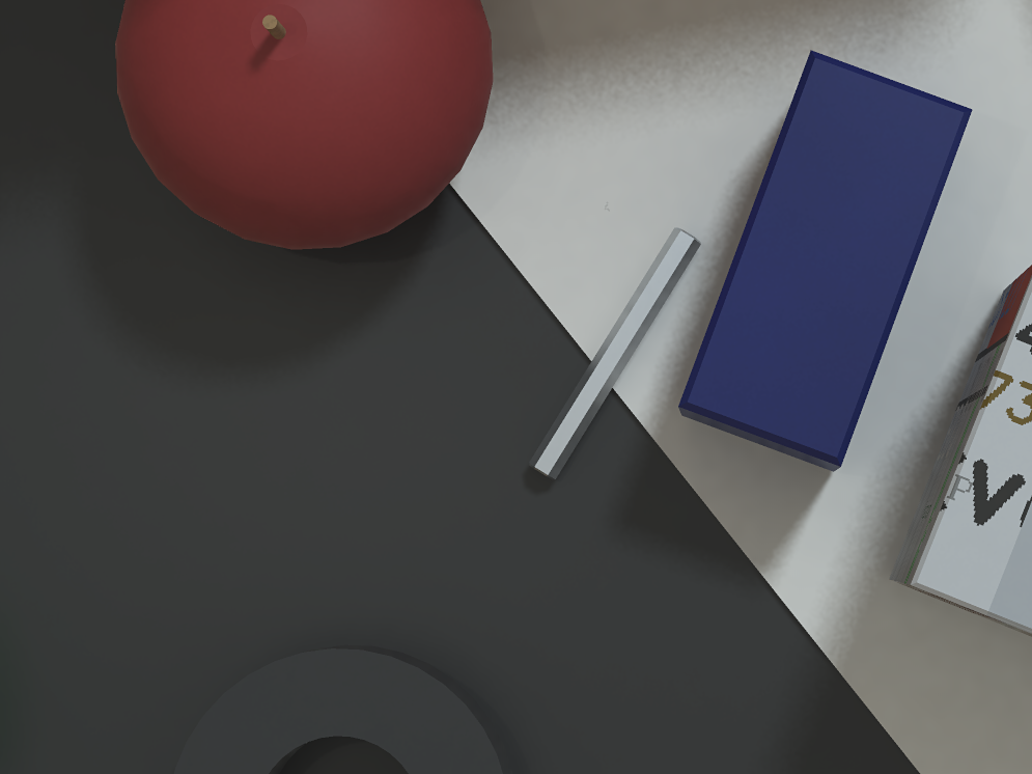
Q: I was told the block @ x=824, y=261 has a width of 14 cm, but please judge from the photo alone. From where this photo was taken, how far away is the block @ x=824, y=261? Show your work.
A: Real size ≈ 3.2 cm
Opposite edges: (743, 231), (905, 291)
Apparent size = √((905 - 743)² + (291 - 231)²) = 173 px
Focal length ≈ 2900 px
Distance from the camera = focal length × real size / apparent size = 2900 × 3.2 / 173 = 53.6 cm
